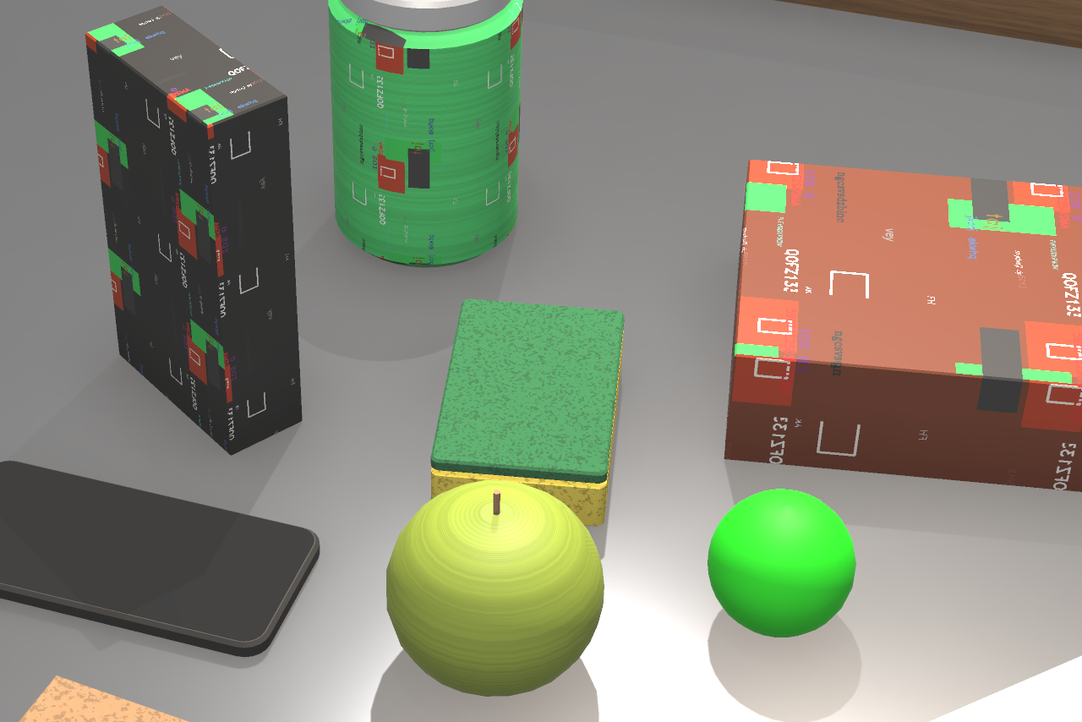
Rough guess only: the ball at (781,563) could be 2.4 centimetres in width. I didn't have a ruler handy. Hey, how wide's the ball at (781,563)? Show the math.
Distance: about 89.4 cm
Endpoints: (707, 563), (855, 563)
Span in pixels = 855 - 707 = 148 px
Focal length: about 2360 px
Actual span = distance * span in pixels / focal length = 89.4 * 148 / 2360 = 5.6 cm
